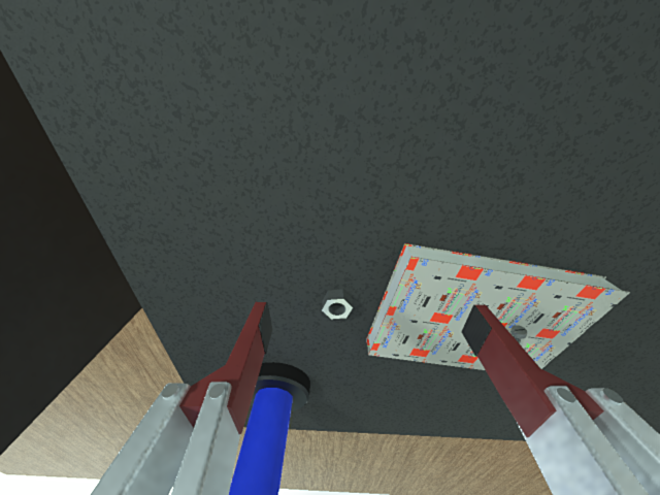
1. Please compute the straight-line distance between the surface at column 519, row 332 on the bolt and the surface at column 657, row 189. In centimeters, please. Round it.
approximately 14 centimeters
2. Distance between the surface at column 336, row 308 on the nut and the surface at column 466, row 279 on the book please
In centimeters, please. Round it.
approximately 12 centimeters
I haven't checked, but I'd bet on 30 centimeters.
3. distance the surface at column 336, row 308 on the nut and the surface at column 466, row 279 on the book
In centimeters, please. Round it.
approximately 12 centimeters
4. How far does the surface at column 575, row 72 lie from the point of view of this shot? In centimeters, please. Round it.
approximately 13 centimeters
